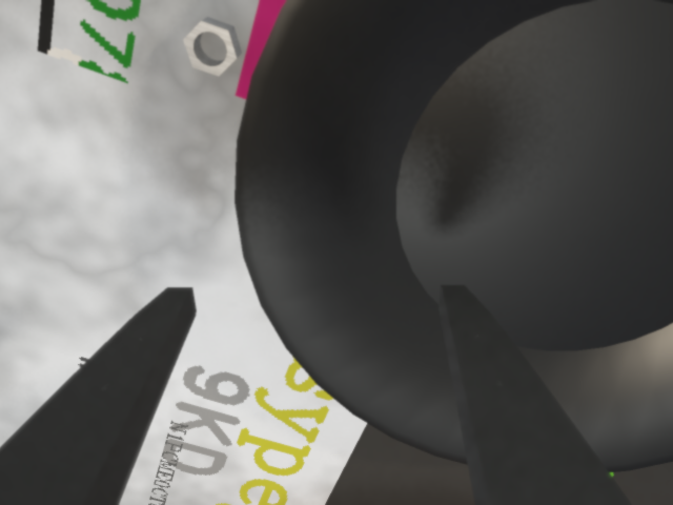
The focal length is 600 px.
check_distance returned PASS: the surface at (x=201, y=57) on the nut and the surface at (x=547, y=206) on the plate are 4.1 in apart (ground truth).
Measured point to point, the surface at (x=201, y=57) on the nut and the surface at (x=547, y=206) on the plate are 4.1 in apart.
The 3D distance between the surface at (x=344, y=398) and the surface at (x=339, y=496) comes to 3.1 in.
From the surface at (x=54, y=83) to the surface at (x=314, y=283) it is 3.6 in.
